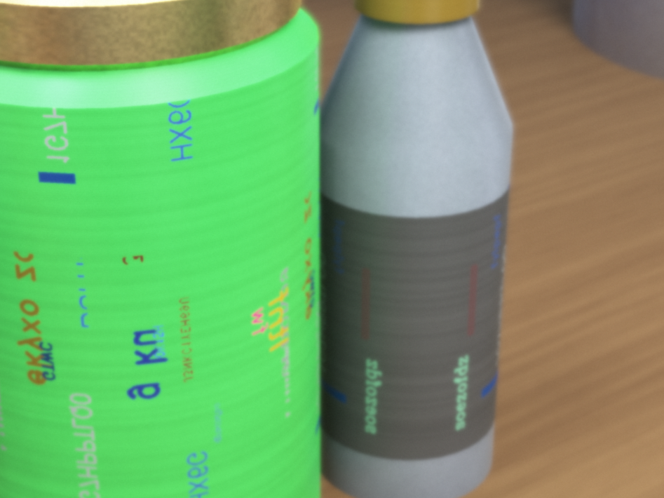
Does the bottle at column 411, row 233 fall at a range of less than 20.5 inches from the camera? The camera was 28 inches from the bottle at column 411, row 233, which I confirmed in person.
No
